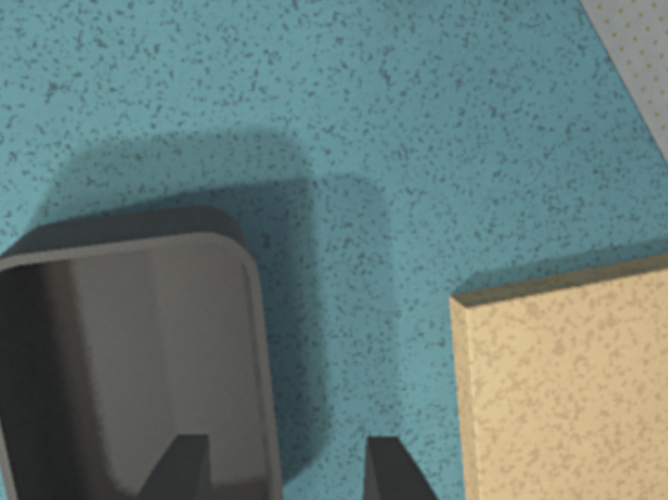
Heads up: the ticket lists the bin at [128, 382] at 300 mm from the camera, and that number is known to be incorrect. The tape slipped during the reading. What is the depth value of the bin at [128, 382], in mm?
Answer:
about 282 mm
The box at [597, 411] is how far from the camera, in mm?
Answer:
about 324 mm
